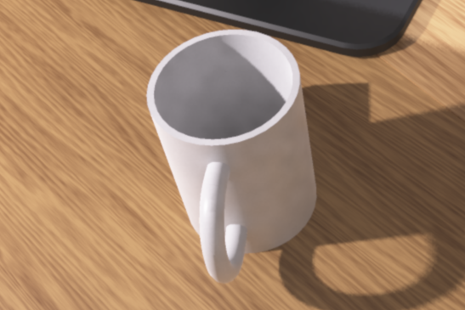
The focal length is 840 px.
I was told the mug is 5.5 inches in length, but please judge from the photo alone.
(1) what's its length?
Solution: 4.1 inches
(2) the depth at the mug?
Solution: 13.6 inches
